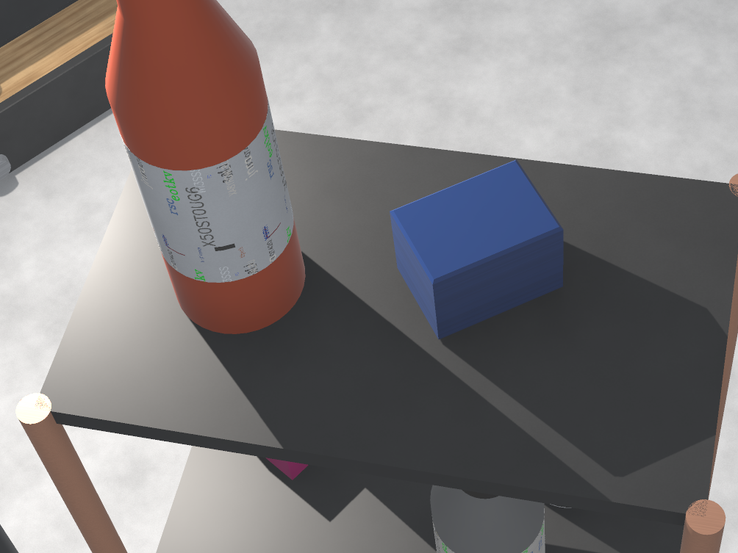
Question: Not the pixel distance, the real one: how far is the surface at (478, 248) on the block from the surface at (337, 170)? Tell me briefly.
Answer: Around 11.6 cm, point to point.

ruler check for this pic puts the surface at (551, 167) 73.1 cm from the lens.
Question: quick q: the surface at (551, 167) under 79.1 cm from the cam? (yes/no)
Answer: yes

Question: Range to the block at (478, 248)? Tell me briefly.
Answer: 65.2 cm.

